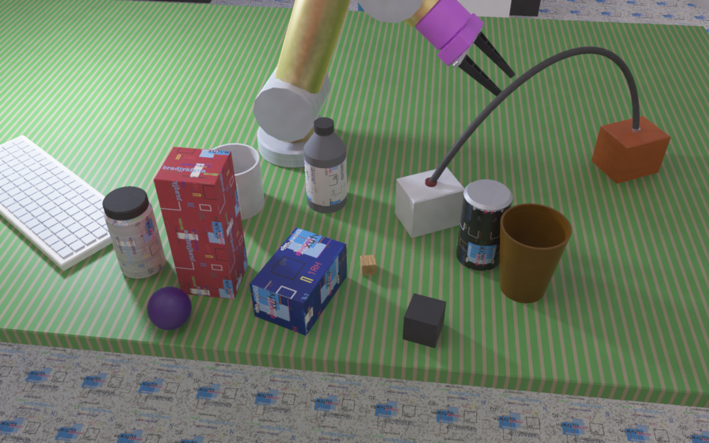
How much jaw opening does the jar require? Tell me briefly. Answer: Something like 6.1 centimeters.
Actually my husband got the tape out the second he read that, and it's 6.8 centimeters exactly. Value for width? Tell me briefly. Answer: 6.8 centimeters wide.
